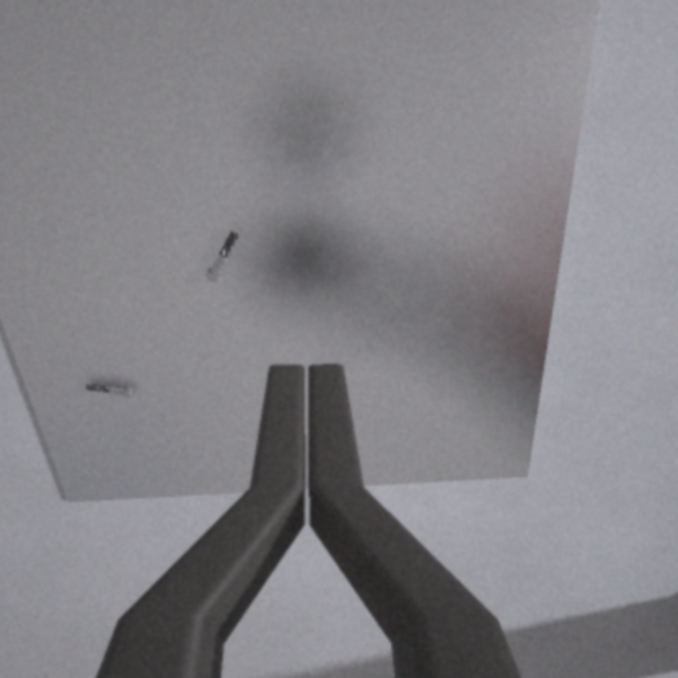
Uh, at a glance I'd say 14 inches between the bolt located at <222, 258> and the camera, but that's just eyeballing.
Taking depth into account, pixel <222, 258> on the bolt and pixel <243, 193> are 1 inch apart.
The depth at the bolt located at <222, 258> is 6.6 inches.
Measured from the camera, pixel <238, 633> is 10.6 inches away.
